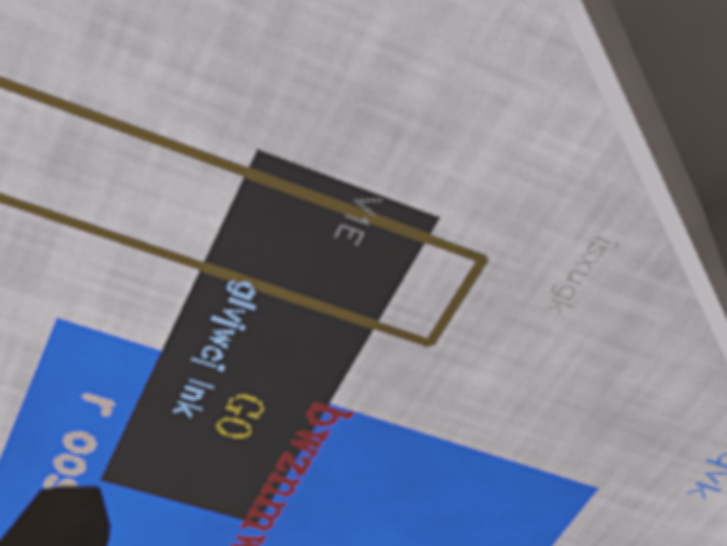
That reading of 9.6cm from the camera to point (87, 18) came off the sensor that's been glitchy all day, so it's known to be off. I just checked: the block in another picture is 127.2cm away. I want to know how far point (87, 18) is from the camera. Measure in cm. 27.8cm.
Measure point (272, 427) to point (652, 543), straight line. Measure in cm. 12.3cm.
